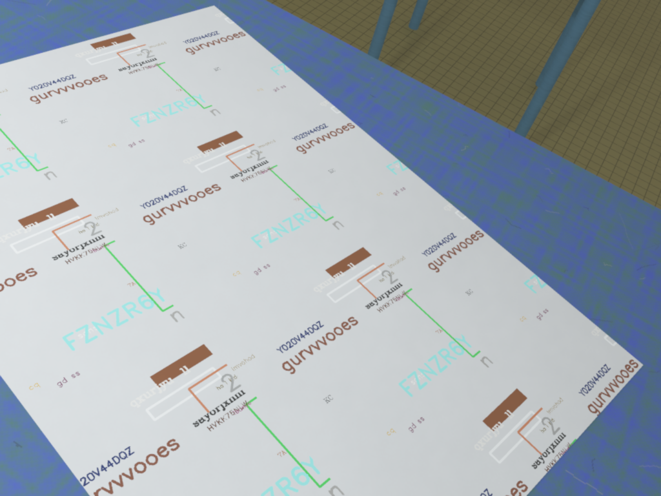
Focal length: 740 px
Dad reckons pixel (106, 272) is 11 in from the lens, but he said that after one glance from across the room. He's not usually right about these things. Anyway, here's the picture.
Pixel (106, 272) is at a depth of 11.3 in.
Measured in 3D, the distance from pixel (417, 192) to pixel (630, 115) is 72.7 in.
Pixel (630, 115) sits 79 in from the camera.
